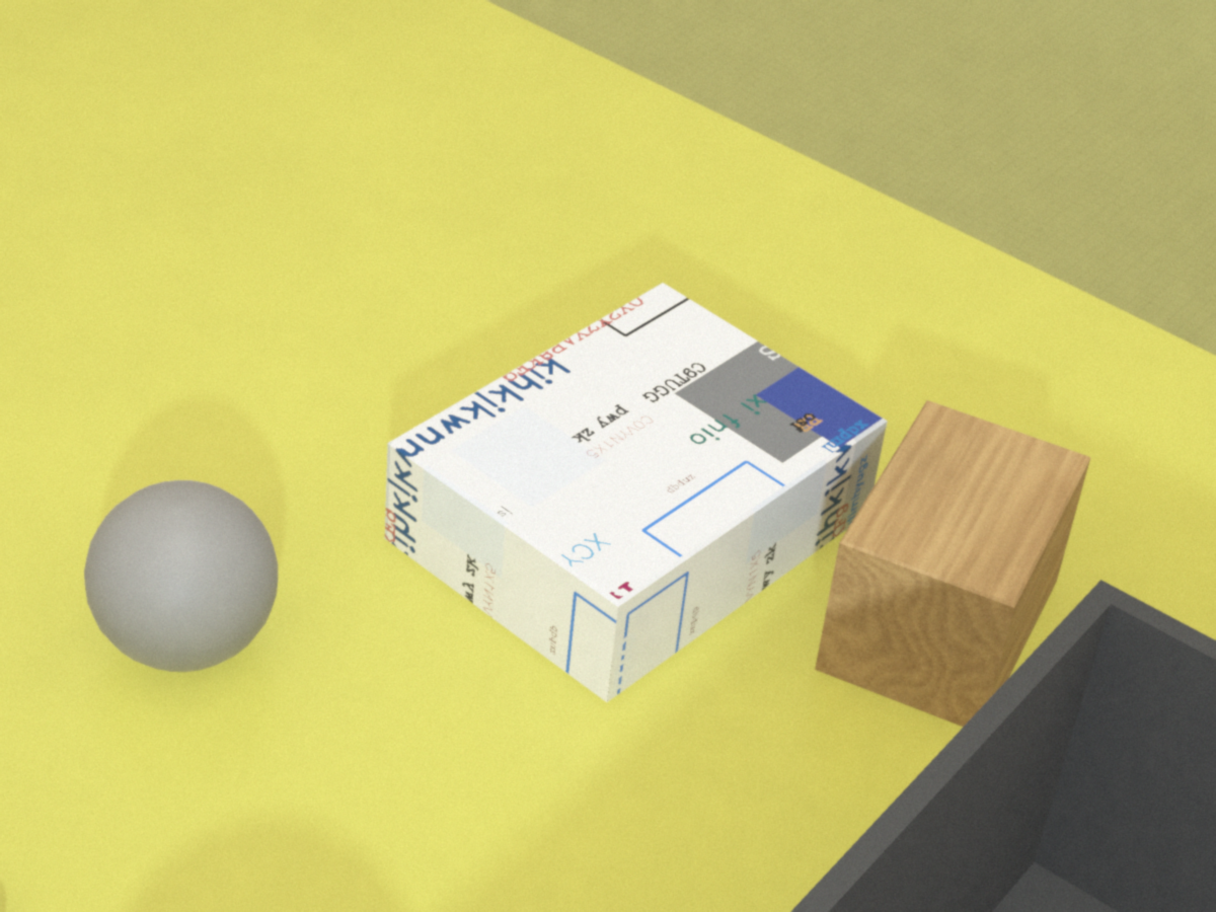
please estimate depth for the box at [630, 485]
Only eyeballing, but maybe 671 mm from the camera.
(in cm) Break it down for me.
Physical size ~ 9.4 cm
Endpoints: (464, 596), (790, 361)
Size in the image = sqrt((790 - 464)**2 + (596 - 361)**2) = 402 px
Focal length ~ 2460 px
Distance from the camera = focal length * physical size / size in the image = 2460 * 9.4 / 402 = 57.5 cm
